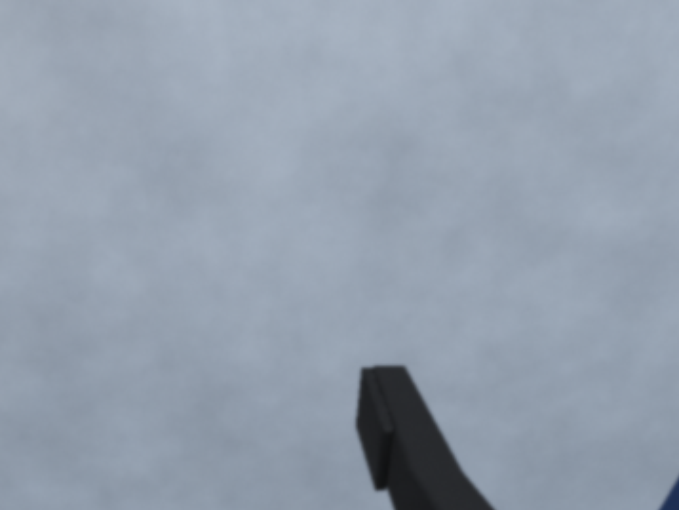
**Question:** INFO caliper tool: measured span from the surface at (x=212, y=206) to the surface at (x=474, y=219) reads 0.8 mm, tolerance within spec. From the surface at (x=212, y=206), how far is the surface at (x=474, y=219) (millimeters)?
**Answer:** Roughly 138 mm. The 0.8 mm figure must have the wrong number or unit.

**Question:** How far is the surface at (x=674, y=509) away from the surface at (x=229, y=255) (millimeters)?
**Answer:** About 1536 mm.

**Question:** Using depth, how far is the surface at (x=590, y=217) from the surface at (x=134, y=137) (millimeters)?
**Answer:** It comes to 243 mm.

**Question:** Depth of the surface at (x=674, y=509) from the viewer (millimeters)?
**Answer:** Roughly 1766 mm.

